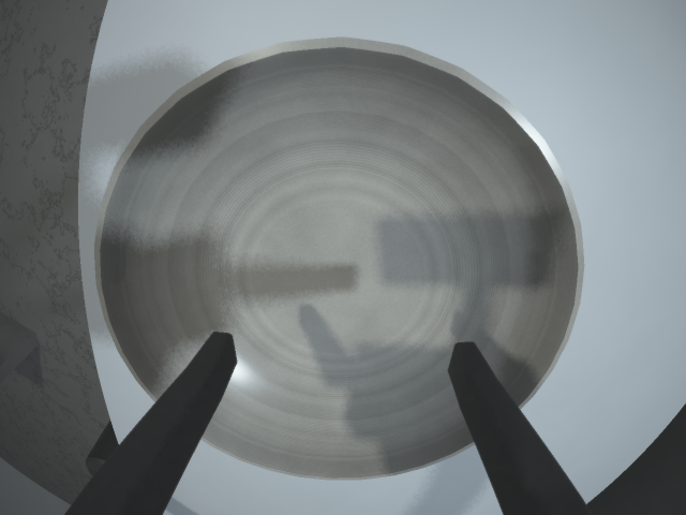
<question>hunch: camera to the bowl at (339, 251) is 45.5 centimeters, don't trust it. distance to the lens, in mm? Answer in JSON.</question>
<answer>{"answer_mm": 147}</answer>
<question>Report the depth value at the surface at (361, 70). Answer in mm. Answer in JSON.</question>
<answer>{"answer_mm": 90}</answer>
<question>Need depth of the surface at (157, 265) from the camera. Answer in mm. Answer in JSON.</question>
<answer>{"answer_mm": 130}</answer>
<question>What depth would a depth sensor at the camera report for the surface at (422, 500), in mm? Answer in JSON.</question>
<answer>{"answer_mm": 245}</answer>
